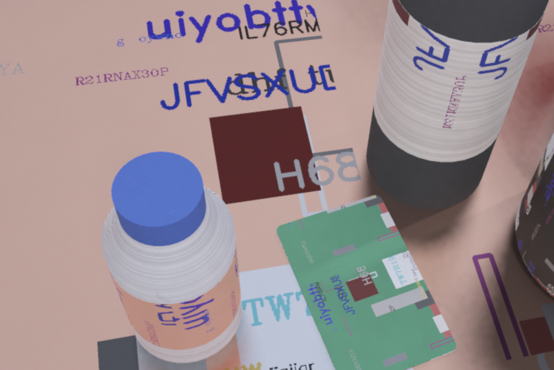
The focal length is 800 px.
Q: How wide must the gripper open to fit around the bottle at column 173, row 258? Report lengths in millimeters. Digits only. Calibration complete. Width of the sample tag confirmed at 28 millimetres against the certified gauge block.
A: 45
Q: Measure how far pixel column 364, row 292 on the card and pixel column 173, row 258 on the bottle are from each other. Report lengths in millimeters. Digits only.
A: 111
